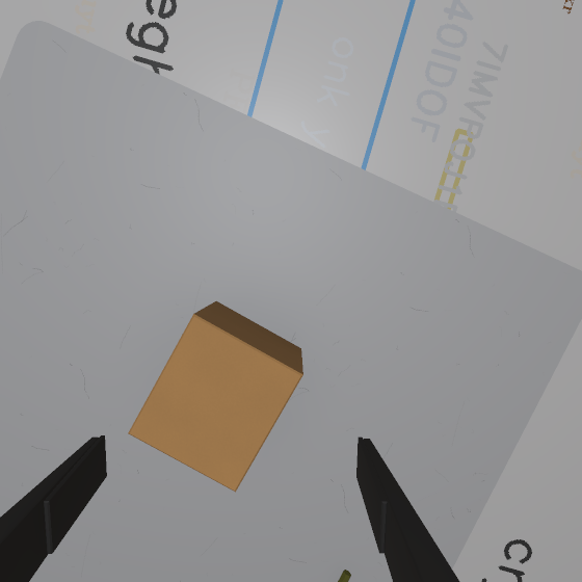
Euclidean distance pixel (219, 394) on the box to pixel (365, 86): 17.9 centimeters
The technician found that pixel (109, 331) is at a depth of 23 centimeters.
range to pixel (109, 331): 23 centimeters
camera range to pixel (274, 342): 20.8 centimeters
